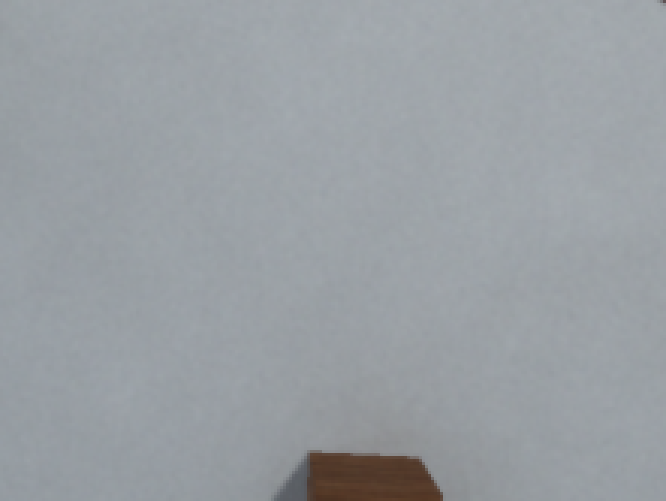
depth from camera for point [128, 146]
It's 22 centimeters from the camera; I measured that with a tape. 22 centimeters.
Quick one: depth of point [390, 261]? That's 22.7 centimeters.
